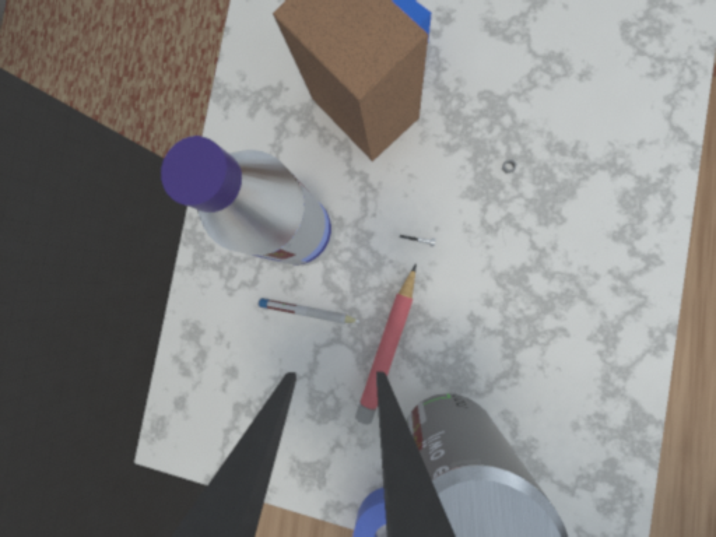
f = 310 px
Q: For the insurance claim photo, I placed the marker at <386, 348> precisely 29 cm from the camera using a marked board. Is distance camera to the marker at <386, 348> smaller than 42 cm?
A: Yep.
